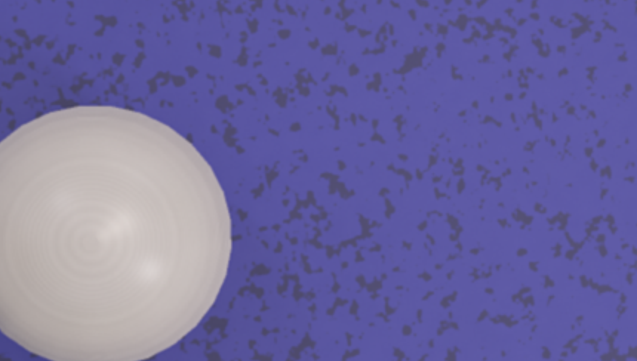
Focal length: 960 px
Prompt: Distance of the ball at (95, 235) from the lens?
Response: 22 centimetres

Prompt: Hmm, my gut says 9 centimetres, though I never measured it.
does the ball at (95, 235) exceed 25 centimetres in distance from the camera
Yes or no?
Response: no

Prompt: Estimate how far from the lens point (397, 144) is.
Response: 30 centimetres

